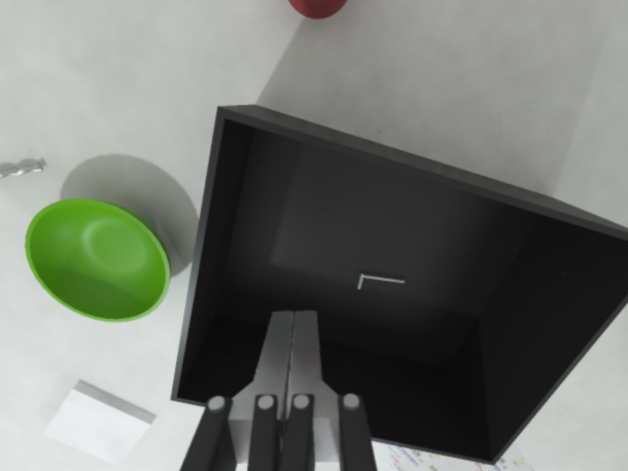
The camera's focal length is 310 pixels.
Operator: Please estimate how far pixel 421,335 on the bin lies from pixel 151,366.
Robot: 24.4 cm
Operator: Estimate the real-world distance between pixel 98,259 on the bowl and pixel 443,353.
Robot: 29.4 cm
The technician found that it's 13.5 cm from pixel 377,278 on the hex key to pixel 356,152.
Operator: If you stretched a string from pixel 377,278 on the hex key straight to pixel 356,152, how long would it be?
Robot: 13.5 cm
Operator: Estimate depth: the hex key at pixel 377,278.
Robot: 24.4 cm
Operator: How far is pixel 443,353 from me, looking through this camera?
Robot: 27.7 cm
